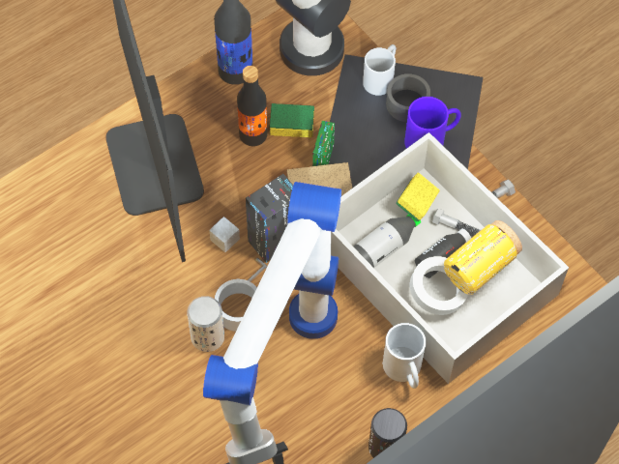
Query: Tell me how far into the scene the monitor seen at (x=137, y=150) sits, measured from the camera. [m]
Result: Around 2.98 m.
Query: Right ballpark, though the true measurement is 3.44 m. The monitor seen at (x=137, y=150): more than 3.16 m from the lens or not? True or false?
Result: true
